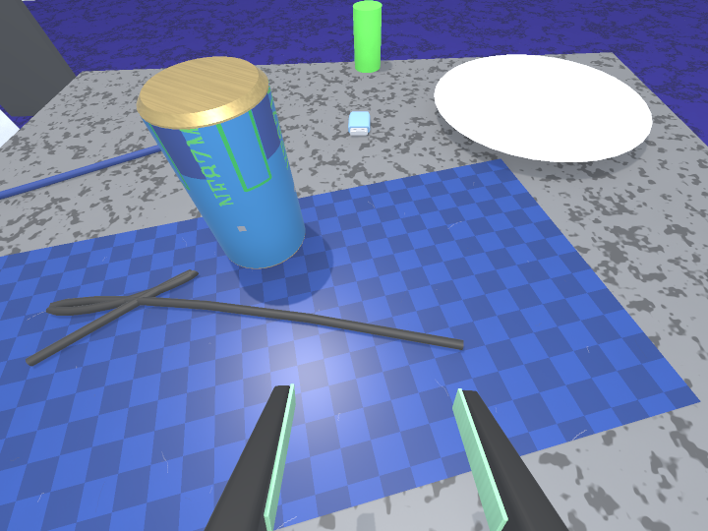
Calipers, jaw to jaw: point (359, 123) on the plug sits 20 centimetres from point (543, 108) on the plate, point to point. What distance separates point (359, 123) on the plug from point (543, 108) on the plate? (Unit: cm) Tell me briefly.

Straight line: 20 centimetres.

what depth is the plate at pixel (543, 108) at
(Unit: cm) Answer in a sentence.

That's 34.3 centimetres.

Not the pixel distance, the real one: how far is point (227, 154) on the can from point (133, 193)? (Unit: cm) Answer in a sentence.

It comes to 20.2 centimetres.

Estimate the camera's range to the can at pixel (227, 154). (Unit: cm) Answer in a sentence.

It's 15.8 centimetres away.

